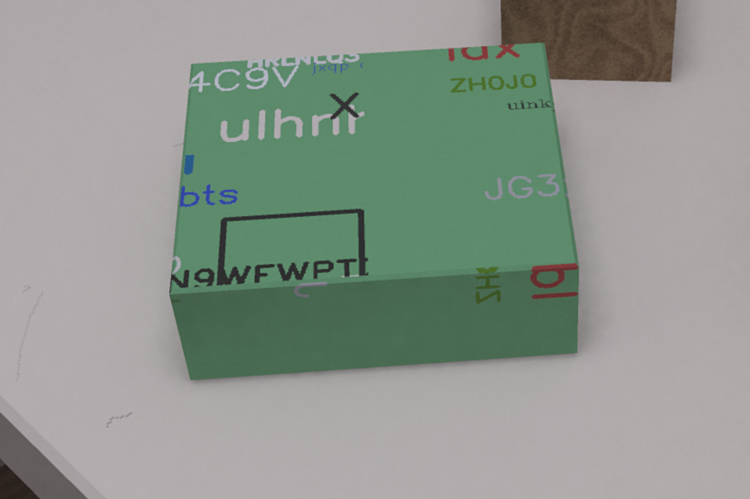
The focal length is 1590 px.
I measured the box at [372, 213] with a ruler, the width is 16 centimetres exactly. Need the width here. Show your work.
True span ≈ 16.0 cm, as given
Answer: 16.0 cm
